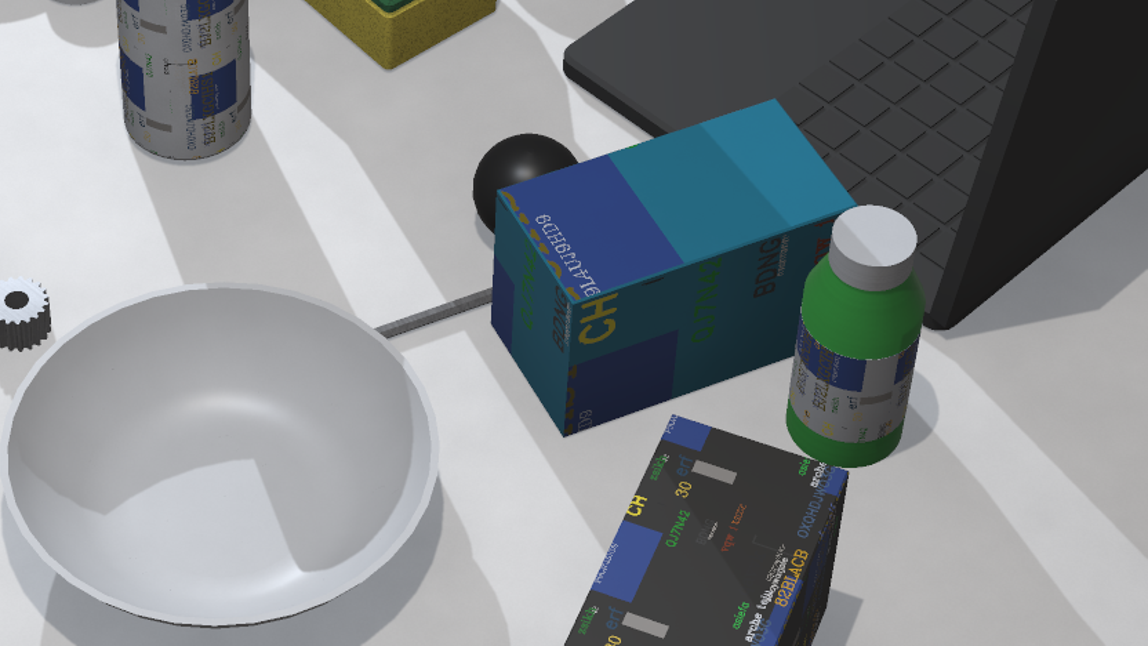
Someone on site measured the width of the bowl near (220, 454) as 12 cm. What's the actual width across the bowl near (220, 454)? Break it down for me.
Real span ≈ 12.0 cm (given)
There's nothing to calculate: the width is 12.0 cm.
